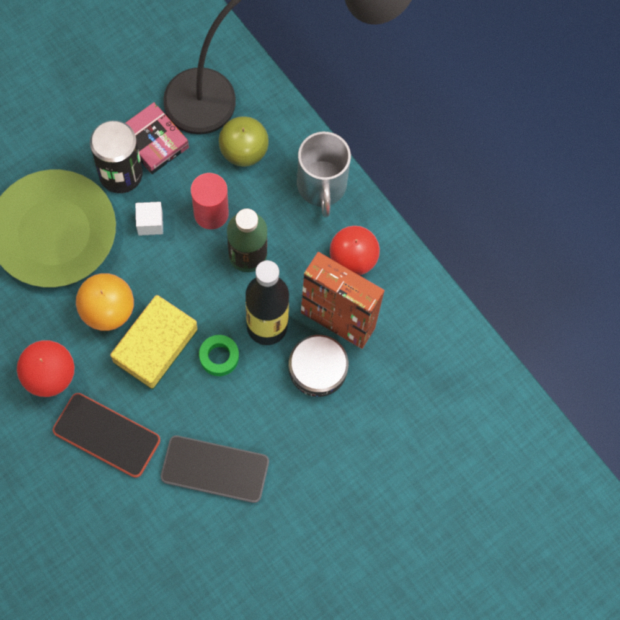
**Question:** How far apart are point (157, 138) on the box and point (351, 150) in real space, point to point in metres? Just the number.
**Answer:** 0.77

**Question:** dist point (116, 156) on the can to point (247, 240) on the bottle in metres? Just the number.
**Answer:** 0.22

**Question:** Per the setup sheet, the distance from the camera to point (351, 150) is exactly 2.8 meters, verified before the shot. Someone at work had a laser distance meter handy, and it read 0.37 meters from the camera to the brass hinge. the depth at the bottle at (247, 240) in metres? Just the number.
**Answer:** 1.97

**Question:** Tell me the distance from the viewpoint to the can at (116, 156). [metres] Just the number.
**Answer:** 1.99

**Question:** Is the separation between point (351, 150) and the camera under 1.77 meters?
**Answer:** no

